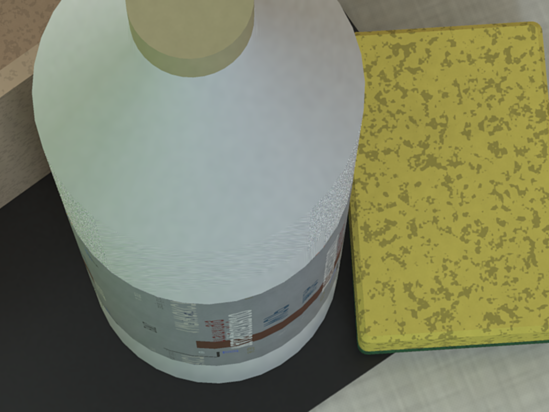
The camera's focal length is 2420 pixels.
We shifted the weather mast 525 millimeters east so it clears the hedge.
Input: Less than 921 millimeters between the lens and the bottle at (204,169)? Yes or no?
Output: yes
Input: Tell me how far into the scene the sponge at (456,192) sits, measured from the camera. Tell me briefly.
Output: Roughly 843 millimeters.
